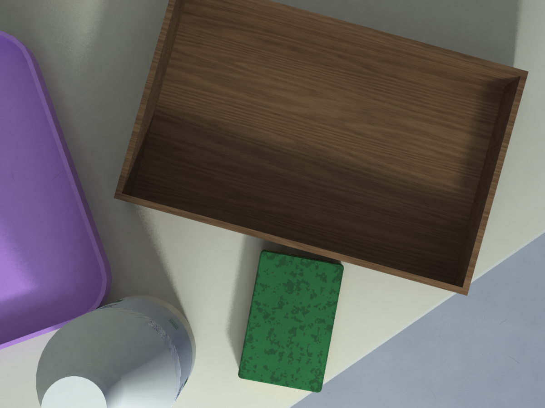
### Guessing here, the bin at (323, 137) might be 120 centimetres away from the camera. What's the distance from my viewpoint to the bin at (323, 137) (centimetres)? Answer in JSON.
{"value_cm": 91.2}

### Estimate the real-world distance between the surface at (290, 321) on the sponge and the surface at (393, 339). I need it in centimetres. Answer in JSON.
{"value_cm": 65.5}

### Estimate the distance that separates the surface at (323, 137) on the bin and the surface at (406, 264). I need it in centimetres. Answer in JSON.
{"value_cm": 10.4}

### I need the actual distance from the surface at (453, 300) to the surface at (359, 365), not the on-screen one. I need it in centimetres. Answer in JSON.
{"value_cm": 13}

